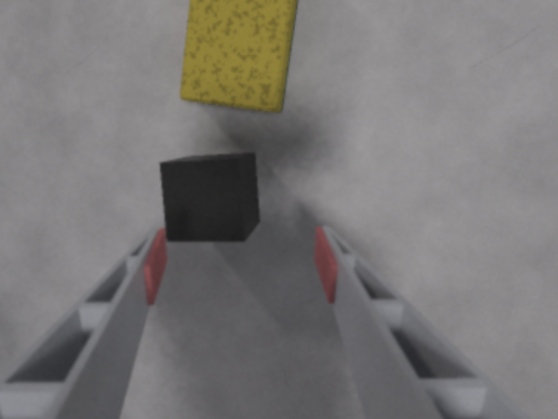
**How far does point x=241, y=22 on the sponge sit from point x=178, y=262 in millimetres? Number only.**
174

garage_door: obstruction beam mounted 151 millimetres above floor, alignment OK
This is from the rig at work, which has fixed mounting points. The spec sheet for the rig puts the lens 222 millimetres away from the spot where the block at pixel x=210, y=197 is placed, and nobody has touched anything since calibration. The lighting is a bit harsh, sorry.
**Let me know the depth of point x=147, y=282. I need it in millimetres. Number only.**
122

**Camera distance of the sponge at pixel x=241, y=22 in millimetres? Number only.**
216

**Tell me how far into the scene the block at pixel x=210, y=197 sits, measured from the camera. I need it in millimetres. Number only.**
222

